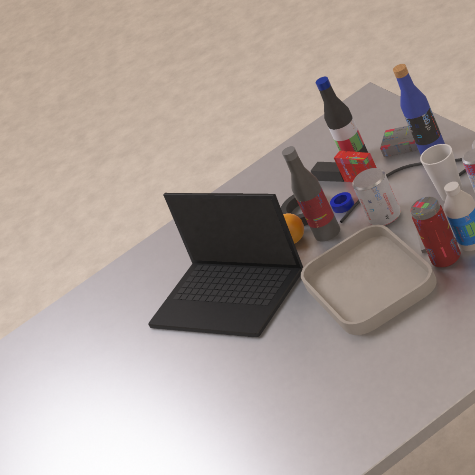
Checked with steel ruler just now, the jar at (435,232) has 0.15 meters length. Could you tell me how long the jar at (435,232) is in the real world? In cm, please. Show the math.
Real size ≈ 15.0 cm (as stated)
So the length is 15.0 cm.
